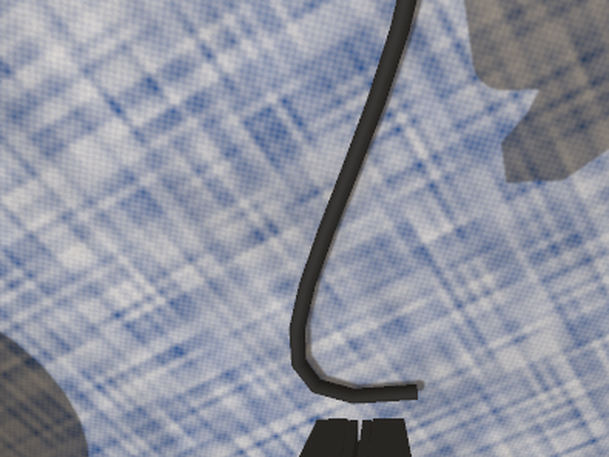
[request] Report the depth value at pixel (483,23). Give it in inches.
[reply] 6.3 inches
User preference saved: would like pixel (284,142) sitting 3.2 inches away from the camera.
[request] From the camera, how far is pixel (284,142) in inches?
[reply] 7.2 inches
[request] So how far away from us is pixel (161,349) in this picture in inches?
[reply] 8.9 inches
